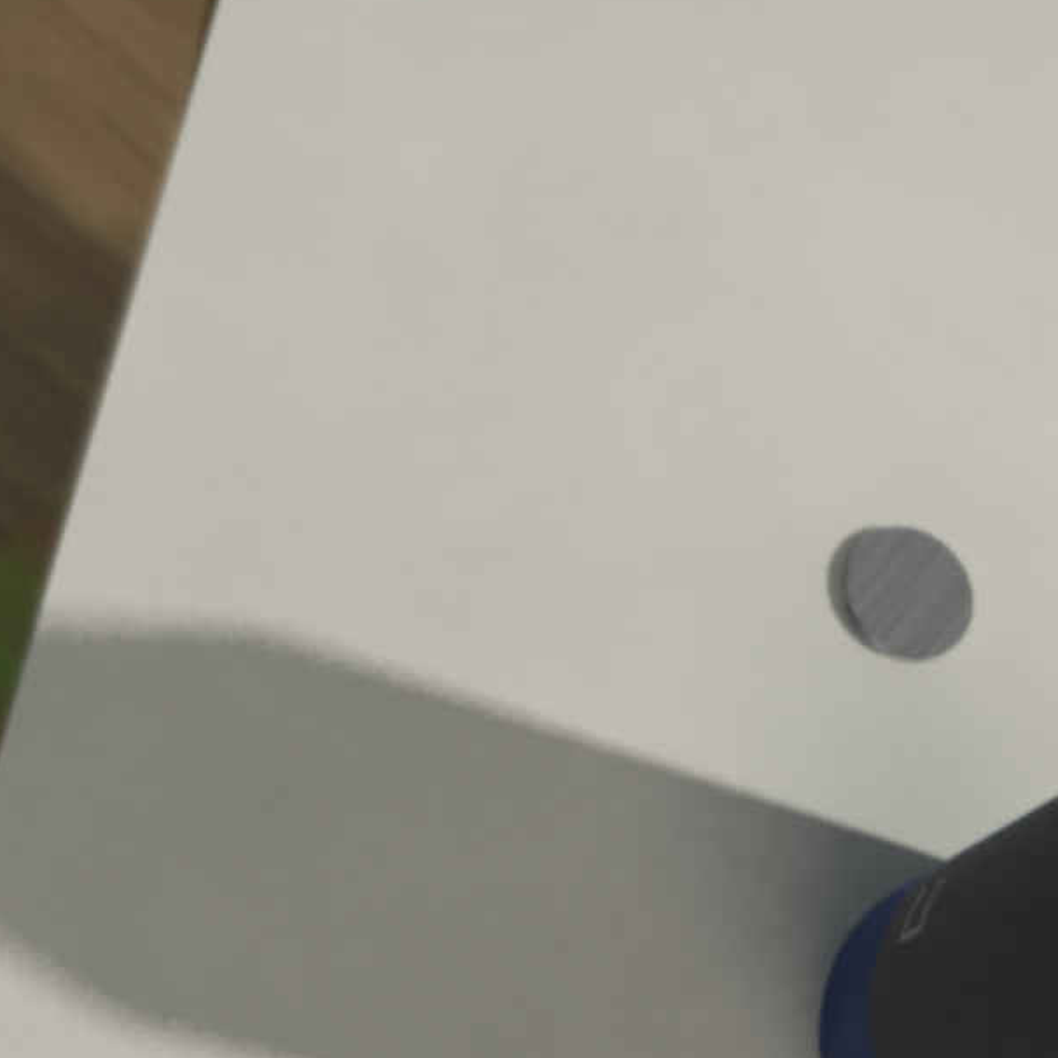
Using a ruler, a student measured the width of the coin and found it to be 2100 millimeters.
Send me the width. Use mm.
About 18 millimeters, going by the photo. Is 2100 millimeters a typo?
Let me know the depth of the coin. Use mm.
About 259 millimeters
